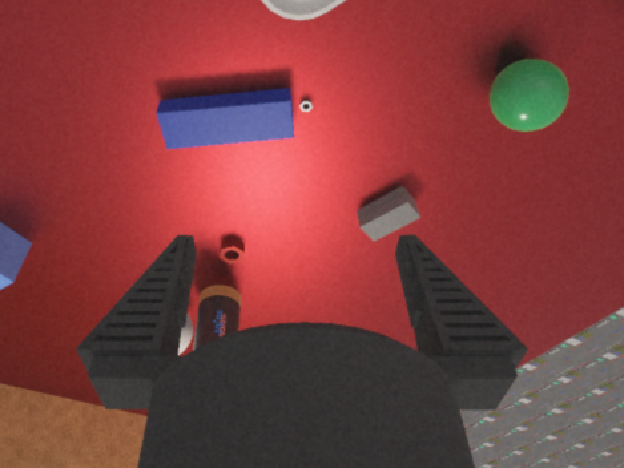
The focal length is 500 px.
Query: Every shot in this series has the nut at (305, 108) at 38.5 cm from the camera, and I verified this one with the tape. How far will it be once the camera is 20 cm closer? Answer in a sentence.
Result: That would be 18.5 cm.
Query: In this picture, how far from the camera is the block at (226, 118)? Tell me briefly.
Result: 36.8 cm from the camera.
